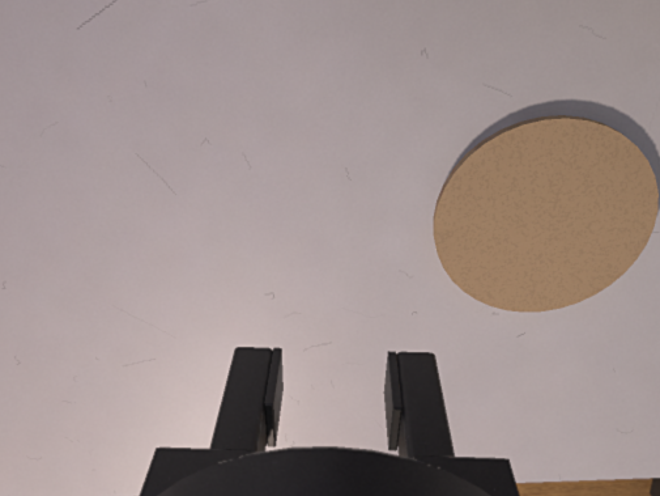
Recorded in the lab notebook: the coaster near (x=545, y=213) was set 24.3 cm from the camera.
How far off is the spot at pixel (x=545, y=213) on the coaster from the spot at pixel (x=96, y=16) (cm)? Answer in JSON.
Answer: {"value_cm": 20.3}
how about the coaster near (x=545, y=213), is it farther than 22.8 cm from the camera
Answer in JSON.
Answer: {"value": true}
